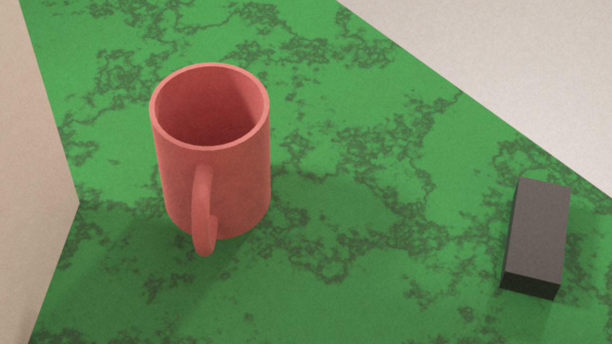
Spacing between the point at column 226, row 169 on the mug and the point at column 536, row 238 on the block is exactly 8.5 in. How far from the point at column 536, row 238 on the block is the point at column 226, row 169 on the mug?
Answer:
8.5 in
